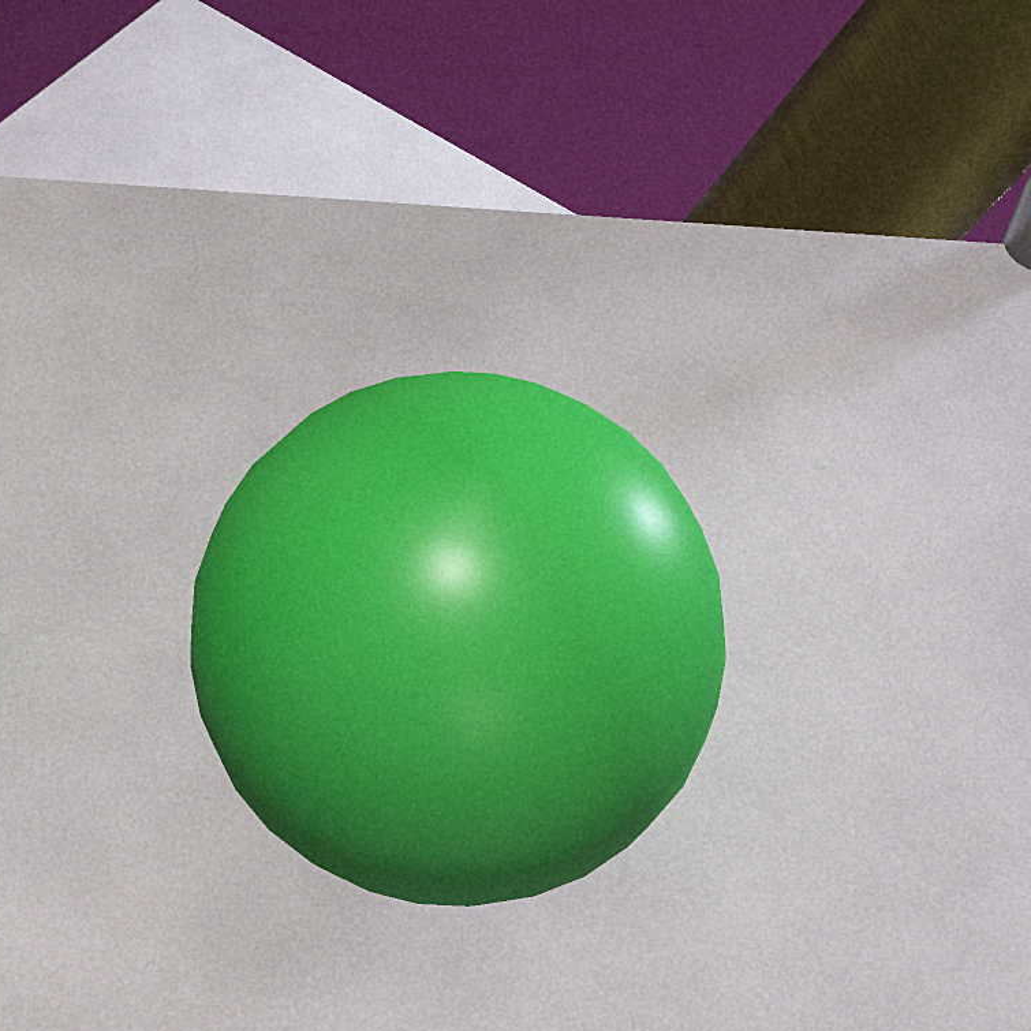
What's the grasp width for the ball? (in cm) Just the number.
6.9
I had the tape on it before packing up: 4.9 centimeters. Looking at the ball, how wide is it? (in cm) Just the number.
4.9
